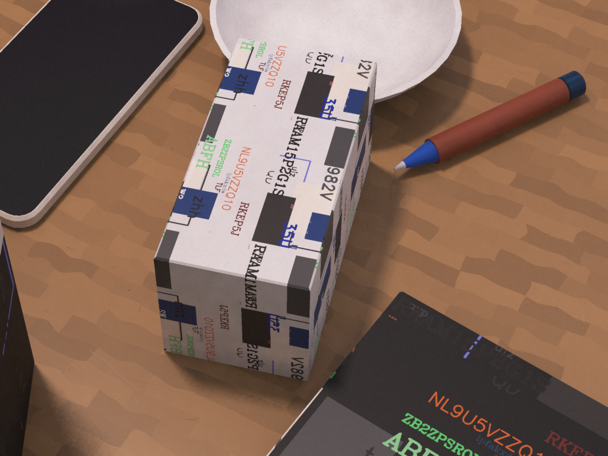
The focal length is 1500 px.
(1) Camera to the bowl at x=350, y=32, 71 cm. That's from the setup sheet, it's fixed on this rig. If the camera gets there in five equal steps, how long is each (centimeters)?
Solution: 14.2 cm
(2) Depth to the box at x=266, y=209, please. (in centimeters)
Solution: 56.8 cm
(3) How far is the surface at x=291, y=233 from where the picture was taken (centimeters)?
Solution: 56.1 cm
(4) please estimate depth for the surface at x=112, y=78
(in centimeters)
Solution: 68.5 cm
